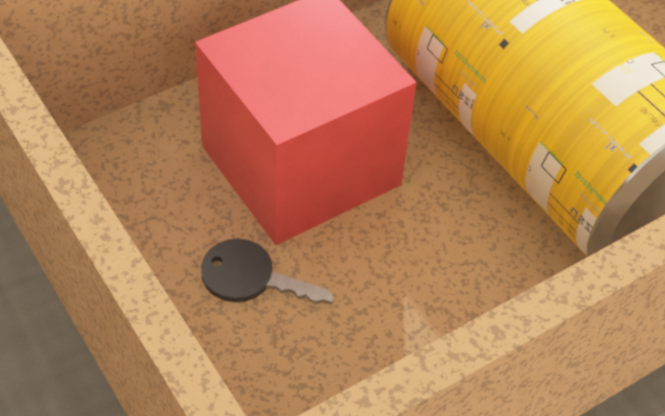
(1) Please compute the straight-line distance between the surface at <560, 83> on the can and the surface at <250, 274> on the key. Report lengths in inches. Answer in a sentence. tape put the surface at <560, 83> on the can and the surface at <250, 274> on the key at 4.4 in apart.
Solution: The Euclidean distance from the surface at <560, 83> on the can to the surface at <250, 274> on the key measures 4.4 in.
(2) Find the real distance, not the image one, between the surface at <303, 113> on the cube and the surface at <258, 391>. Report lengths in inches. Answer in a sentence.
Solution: Taking depth into account, the surface at <303, 113> on the cube and the surface at <258, 391> are 3.3 in apart.
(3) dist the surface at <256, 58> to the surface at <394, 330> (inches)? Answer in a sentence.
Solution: Taking depth into account, the surface at <256, 58> and the surface at <394, 330> are 3.7 in apart.
